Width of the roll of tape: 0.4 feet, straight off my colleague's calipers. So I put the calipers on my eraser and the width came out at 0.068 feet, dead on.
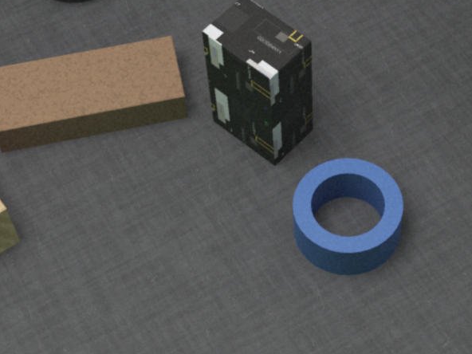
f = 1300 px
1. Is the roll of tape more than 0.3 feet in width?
yes
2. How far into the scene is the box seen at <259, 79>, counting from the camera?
4.7 feet
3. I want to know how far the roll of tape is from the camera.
5 feet
